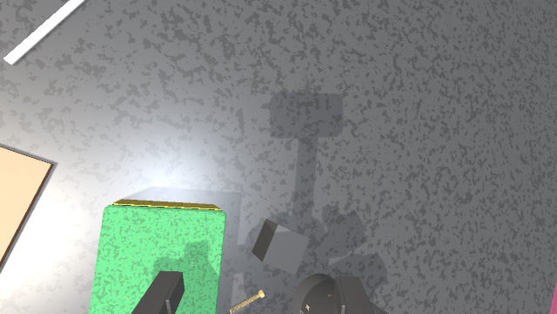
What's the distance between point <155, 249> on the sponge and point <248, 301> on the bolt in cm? Approx. 8.5 centimeters
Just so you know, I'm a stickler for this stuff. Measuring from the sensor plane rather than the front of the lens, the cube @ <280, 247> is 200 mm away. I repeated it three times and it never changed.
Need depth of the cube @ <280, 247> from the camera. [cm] 20 centimeters
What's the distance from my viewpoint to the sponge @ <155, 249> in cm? Approx. 15.8 centimeters
